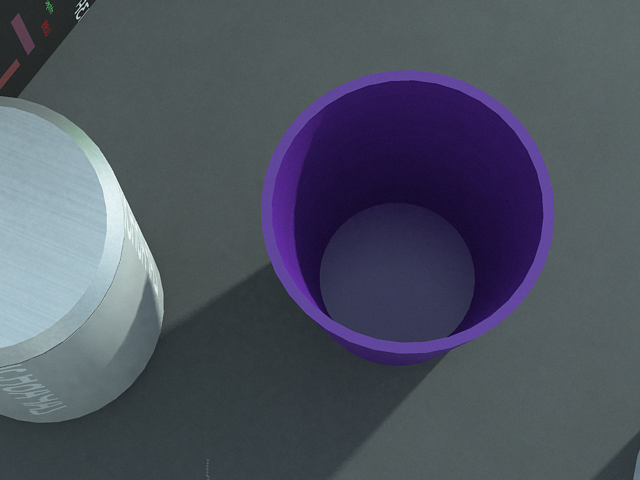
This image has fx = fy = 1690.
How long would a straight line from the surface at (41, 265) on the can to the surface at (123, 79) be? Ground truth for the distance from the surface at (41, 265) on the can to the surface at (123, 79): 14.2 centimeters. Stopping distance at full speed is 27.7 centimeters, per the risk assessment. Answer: 14.2 centimeters
